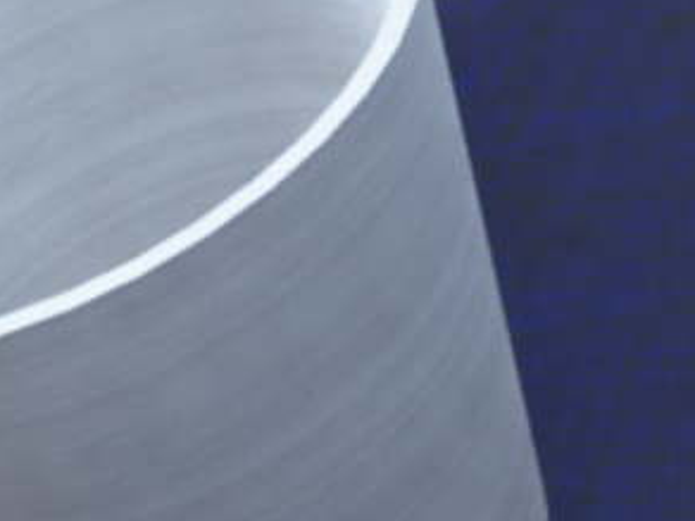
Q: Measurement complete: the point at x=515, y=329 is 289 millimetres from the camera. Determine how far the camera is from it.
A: 289 millimetres
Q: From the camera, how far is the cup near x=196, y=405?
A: 217 millimetres
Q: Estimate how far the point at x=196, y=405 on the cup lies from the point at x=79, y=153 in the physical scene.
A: 61 millimetres
